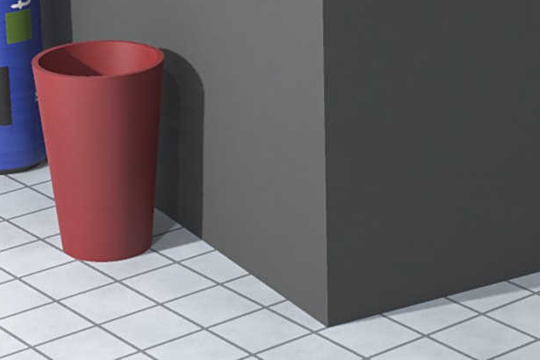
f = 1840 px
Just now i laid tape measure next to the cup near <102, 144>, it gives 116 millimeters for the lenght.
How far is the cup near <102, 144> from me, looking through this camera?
919 millimeters
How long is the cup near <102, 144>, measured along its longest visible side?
116 millimeters
